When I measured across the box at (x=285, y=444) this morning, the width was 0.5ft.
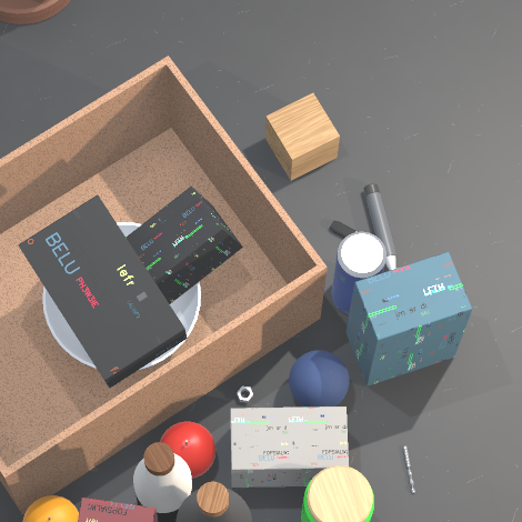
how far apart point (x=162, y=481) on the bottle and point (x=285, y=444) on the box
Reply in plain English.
The vector from point (x=162, y=481) on the bottle to point (x=285, y=444) on the box has a length of 0.7ft.

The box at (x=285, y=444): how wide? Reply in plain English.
Edge to edge, the box at (x=285, y=444) spans 0.5ft.

